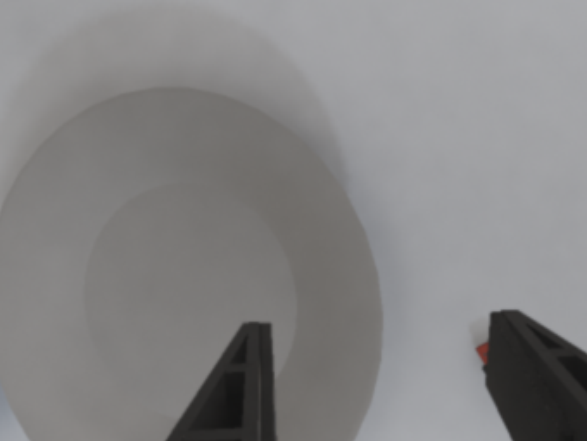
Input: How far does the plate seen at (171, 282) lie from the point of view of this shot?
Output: About 308 mm.
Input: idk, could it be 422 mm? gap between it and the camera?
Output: Somewhere near 308 mm.
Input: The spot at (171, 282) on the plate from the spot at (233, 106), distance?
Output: My estimate is 85 mm.
